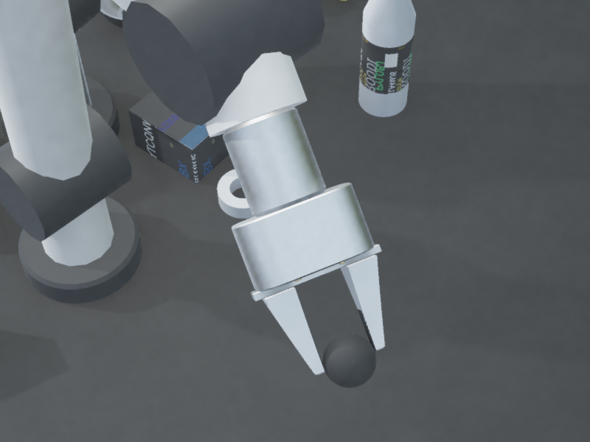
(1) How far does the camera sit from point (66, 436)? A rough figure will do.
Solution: about 101 cm
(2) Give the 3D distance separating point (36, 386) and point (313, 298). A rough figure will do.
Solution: about 30 cm
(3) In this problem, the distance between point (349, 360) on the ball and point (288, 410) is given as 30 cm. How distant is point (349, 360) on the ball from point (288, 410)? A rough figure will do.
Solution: 30 cm
